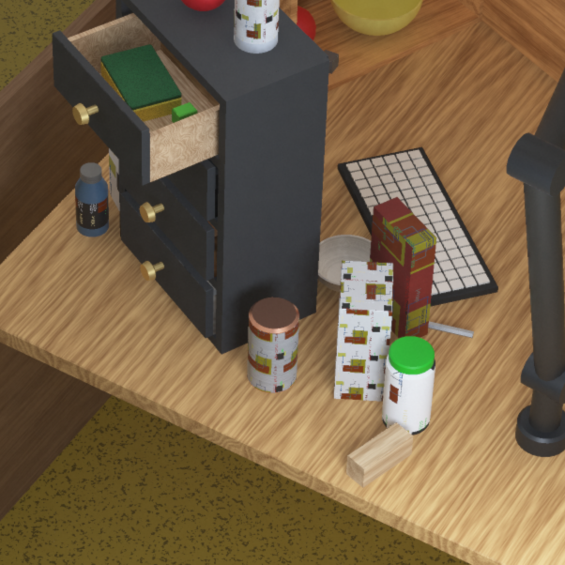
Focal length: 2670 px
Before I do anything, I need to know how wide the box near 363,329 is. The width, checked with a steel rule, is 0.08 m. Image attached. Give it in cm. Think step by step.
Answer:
True size ≈ 8.0 cm (from the question)
There's nothing to calculate: the width is 8.0 cm.
